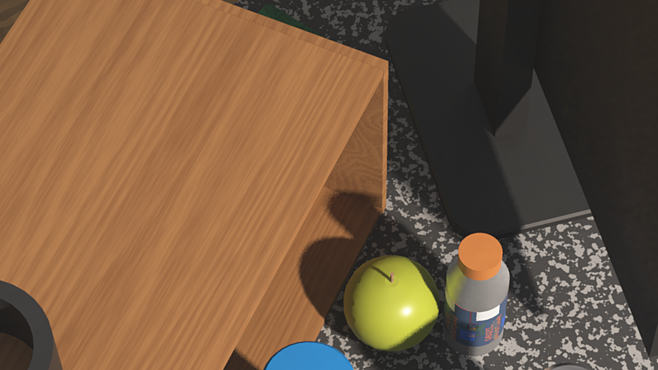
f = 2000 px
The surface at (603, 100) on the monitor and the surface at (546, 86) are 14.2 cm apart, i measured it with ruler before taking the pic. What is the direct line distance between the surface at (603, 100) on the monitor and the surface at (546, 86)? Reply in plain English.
I get 14.2 cm.
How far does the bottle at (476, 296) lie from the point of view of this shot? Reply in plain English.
Depth: 137.7 cm.
